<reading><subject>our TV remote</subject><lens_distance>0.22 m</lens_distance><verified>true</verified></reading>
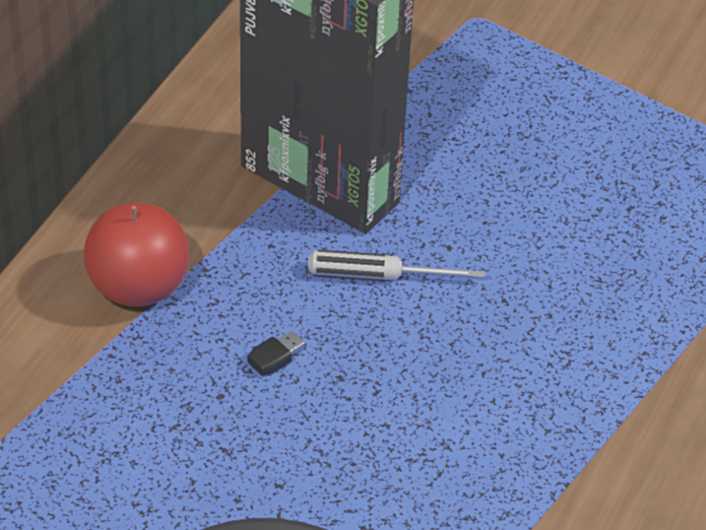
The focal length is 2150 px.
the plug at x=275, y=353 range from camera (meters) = 1.22
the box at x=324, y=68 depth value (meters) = 1.23
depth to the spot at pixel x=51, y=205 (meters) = 1.96
